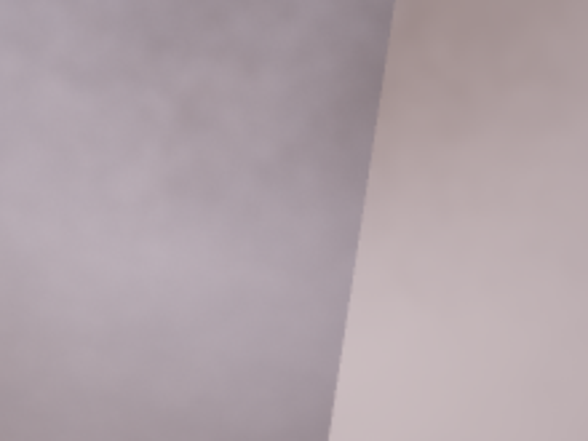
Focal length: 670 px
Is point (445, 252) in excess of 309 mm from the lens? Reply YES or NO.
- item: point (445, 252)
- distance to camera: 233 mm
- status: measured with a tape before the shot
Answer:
NO
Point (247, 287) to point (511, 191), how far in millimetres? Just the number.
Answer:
90
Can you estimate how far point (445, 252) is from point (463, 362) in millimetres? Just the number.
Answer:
53
